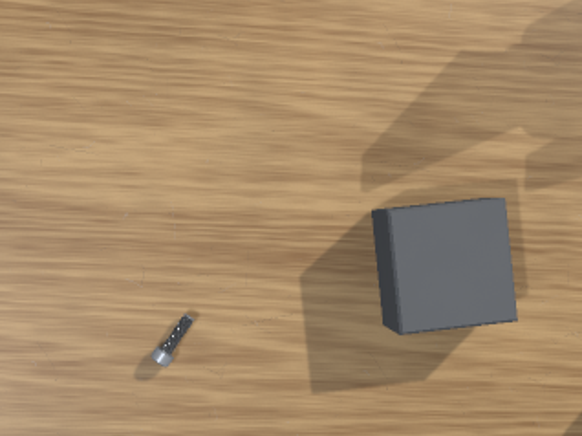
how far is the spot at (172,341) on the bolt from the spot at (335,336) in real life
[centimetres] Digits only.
7.5

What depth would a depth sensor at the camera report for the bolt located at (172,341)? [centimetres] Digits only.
37.6

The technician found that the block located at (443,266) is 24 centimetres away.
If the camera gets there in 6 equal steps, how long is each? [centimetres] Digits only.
4

